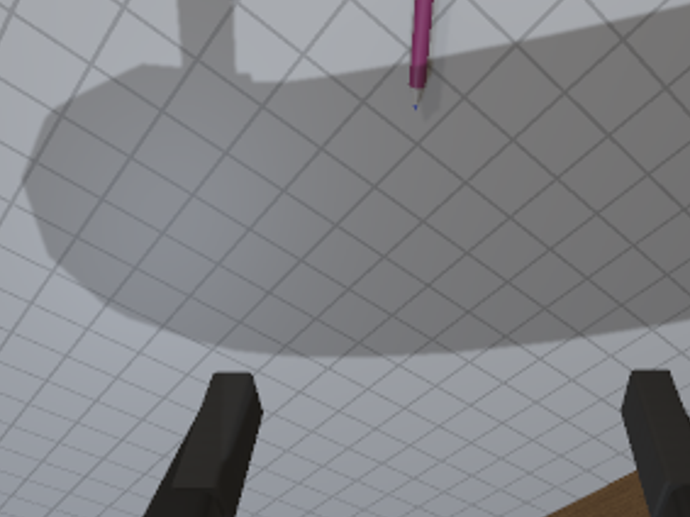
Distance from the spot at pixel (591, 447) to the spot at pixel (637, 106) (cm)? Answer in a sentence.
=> Measured point to point, the spot at pixel (637, 106) and the spot at pixel (591, 447) are 30.5 cm apart.
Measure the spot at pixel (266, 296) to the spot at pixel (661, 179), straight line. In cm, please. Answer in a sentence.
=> The distance from the spot at pixel (266, 296) to the spot at pixel (661, 179) is 24.6 cm.
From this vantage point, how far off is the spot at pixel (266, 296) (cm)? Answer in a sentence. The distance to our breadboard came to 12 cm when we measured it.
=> The range from the camera to the spot at pixel (266, 296) is 41.7 cm.
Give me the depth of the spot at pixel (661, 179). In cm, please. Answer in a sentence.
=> Along the camera's viewing axis, the spot at pixel (661, 179) is 33.2 cm out.
